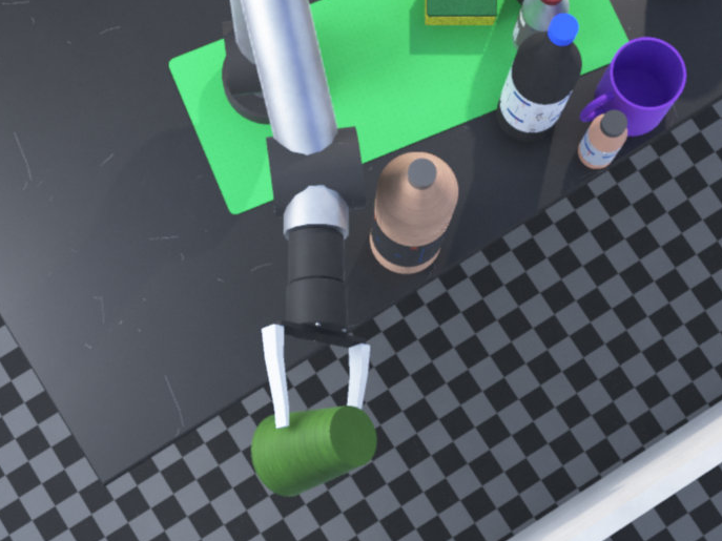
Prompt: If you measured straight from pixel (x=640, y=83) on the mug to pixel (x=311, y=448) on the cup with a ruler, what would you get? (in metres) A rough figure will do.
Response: Roughly 0.7 metres.

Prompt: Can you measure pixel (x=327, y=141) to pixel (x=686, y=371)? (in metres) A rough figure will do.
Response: Roughly 1.3 metres.

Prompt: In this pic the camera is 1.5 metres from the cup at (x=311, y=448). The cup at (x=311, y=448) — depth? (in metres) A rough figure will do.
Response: 1.5 metres.

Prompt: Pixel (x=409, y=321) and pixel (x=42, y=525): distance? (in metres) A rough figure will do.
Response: Roughly 0.7 metres.

